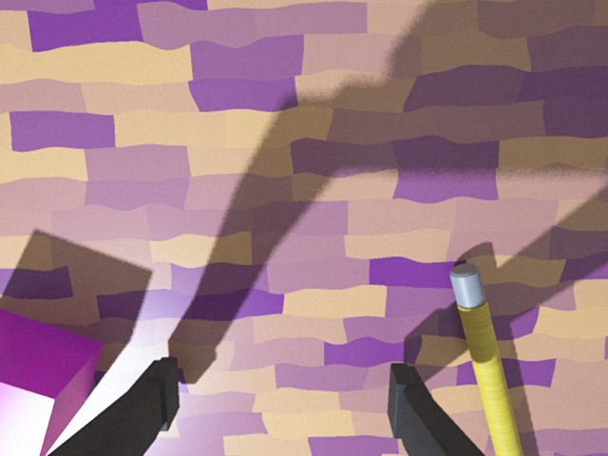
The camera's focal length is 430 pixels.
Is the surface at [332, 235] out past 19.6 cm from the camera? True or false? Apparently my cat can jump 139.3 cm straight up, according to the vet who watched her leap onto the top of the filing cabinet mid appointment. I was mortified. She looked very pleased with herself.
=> false
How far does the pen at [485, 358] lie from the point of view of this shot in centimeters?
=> 16.7
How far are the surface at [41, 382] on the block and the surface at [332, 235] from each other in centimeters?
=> 11.3
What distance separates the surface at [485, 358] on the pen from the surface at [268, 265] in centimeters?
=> 9.1
